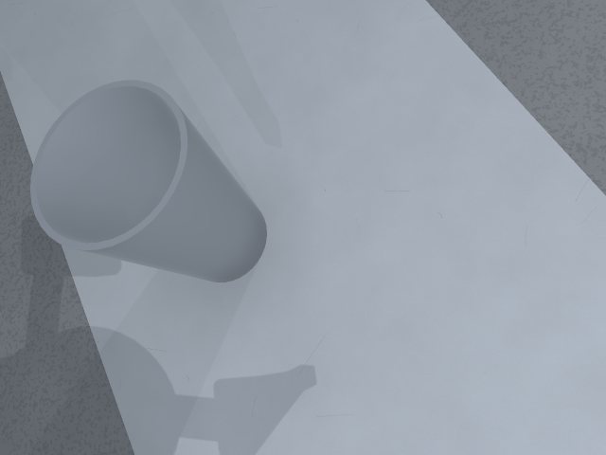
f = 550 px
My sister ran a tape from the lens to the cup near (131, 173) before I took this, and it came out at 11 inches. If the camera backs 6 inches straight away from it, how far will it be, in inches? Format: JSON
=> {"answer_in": 17}
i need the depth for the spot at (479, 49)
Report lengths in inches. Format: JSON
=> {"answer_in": 12.2}
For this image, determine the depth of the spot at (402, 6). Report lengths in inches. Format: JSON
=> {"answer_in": 13.1}
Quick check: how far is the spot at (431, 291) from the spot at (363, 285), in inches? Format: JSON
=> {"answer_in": 1.4}
